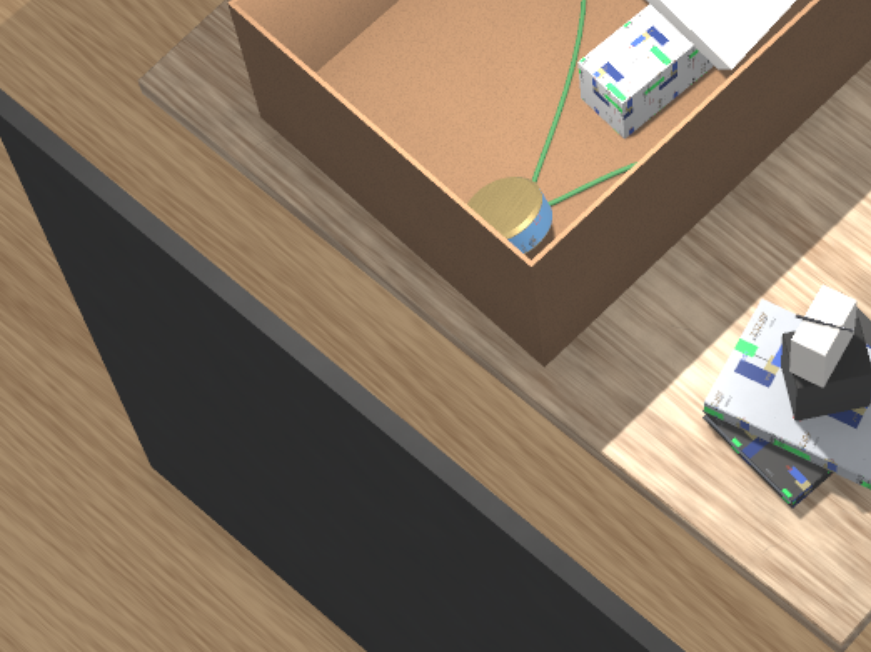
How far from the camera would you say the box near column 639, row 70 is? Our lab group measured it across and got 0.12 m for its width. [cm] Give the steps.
True span ≈ 12.0 cm (your figure)
Edges: (592, 108), (681, 35)
Apparent span = √((681 − 592)² + (108 − 35)²) = 115 px
Focal length ≈ 2960 px
Distance = focal length × true span / apparent span = 2960 × 12.0 / 115 = 308.9 cm
